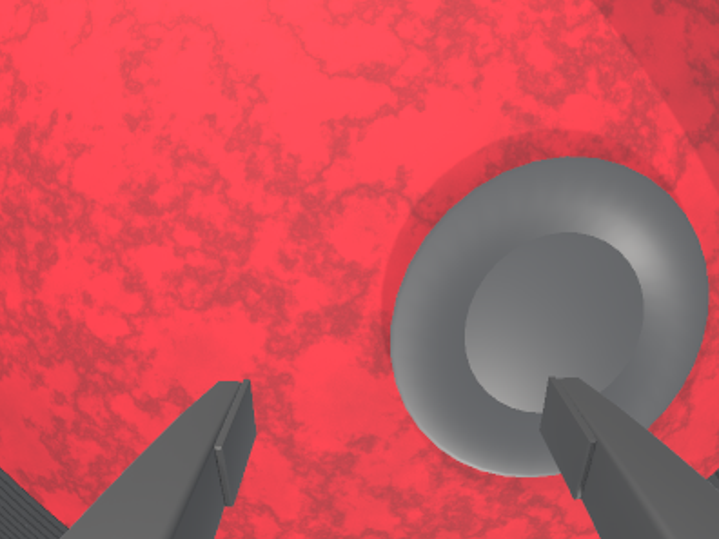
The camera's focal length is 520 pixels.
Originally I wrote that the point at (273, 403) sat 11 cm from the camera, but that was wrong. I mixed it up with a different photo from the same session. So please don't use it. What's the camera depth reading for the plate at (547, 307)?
Around 31 cm.

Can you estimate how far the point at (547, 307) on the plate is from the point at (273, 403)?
Around 19 cm.

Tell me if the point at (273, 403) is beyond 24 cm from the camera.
Yes.

